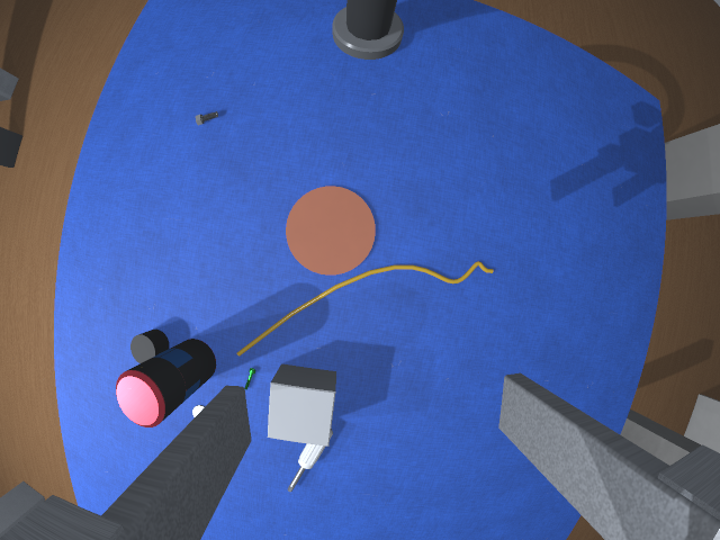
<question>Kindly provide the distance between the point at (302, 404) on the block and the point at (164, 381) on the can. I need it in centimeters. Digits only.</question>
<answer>12.9</answer>
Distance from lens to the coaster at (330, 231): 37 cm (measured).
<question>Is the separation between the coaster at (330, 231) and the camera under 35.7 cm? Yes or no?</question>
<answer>no</answer>
